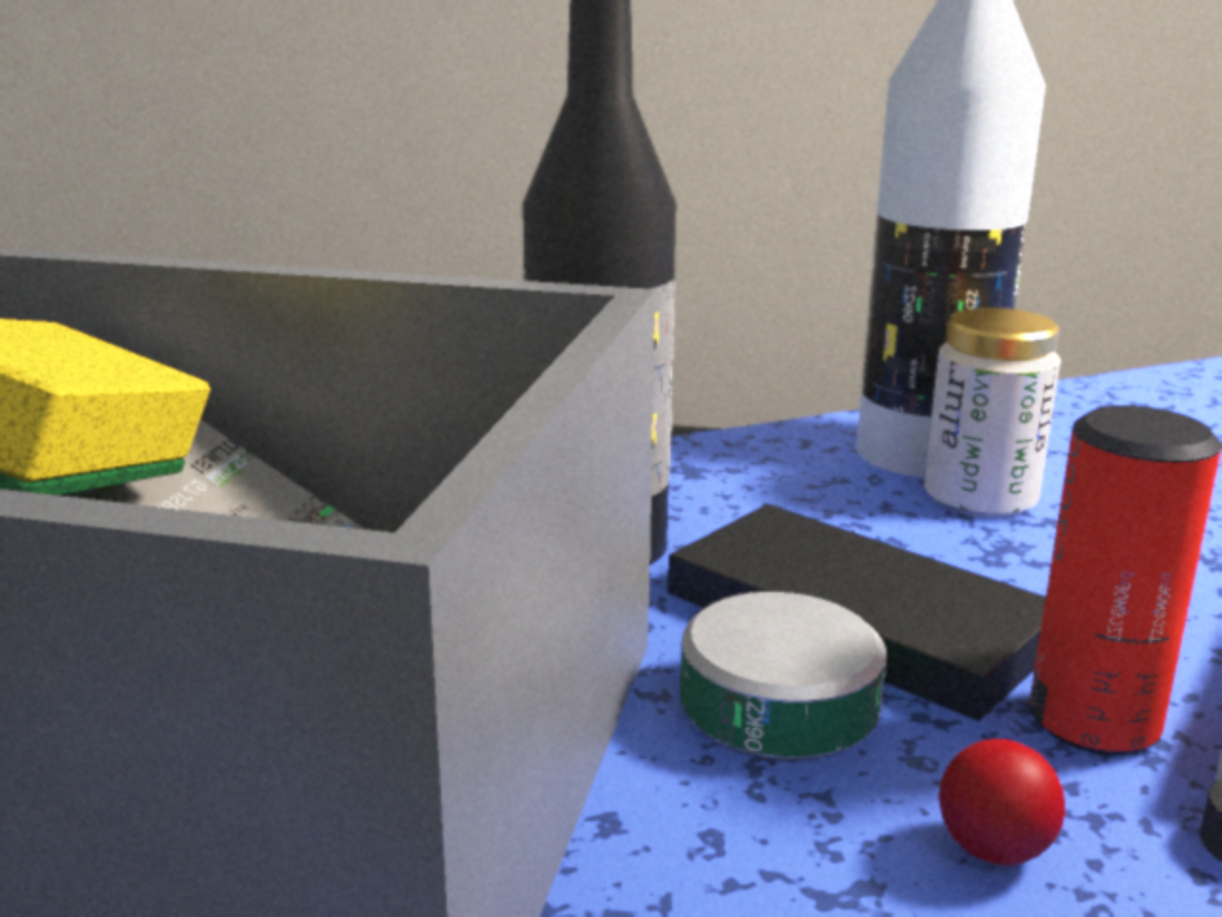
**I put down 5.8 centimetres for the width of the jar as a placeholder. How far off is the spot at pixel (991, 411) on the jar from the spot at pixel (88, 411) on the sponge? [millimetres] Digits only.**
474

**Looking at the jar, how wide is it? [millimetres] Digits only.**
63

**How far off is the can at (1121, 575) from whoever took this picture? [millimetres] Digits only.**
466

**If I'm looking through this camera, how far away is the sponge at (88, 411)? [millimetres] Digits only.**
402

